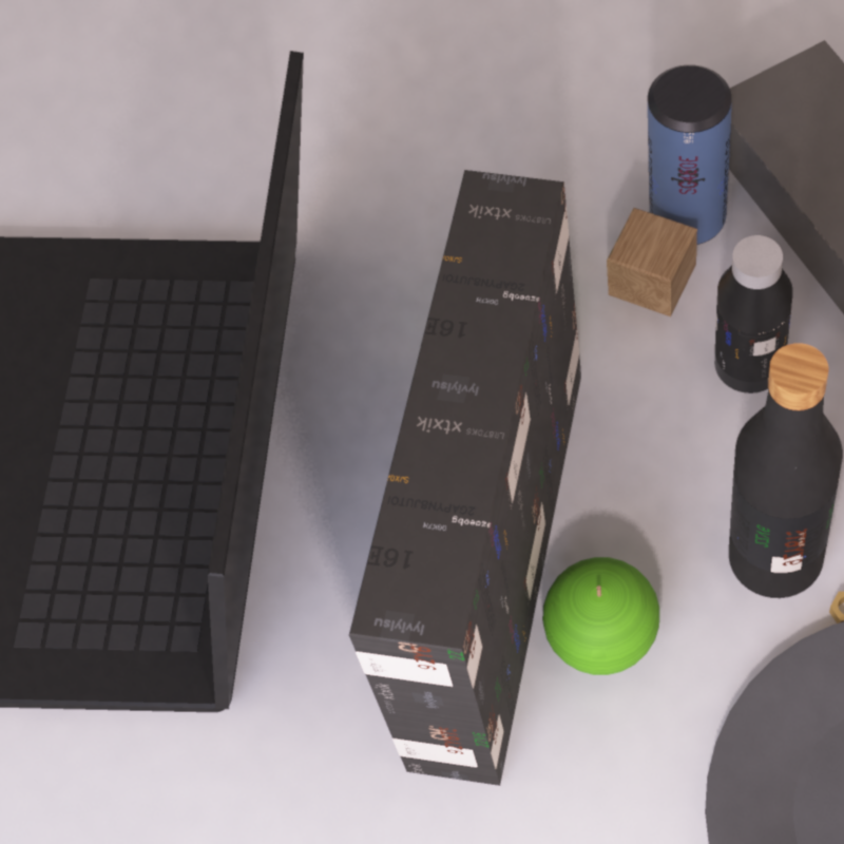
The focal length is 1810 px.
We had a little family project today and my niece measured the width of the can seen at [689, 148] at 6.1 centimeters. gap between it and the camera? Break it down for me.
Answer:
Actual span = 6.1 cm (your figure)
Opposite edges: (648, 154), (728, 154)
Span in pixels = 728 - 648 = 80 px
Depth = focal length * actual span / span in pixels = 1810 * 6.1 / 80 = 138.0 cm
